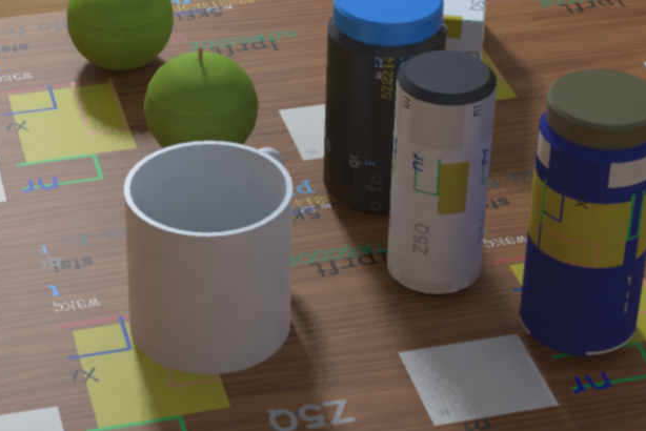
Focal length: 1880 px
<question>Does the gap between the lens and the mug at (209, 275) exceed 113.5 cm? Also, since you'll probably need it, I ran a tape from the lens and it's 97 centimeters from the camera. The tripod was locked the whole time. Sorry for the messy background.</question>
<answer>no</answer>
